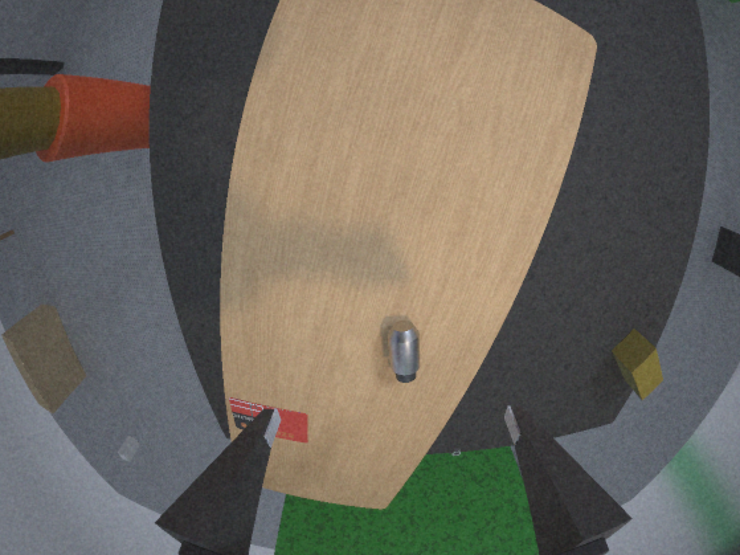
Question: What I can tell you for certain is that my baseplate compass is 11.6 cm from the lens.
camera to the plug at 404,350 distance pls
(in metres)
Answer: ~0.208 m

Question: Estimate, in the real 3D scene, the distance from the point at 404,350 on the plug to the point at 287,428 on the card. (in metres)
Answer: ~0.175 m

